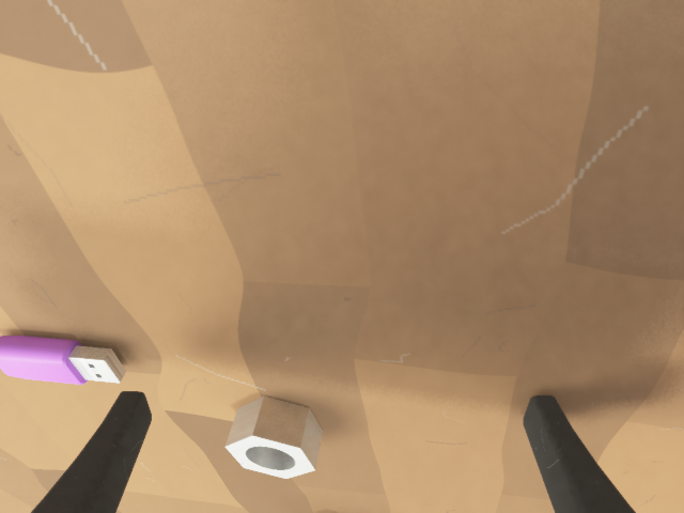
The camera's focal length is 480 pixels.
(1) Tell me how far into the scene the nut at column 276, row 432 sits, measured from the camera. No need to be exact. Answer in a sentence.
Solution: The nut at column 276, row 432 is at a depth of 0.14 meters.
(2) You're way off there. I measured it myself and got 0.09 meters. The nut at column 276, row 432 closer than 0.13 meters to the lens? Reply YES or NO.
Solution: YES
